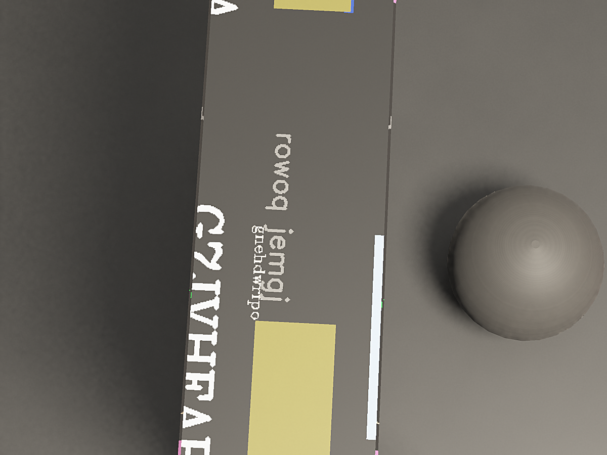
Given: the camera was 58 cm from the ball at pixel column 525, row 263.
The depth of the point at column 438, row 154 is 65 cm.
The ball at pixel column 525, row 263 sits 58 cm from the camera.
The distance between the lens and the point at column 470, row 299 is 59 cm.
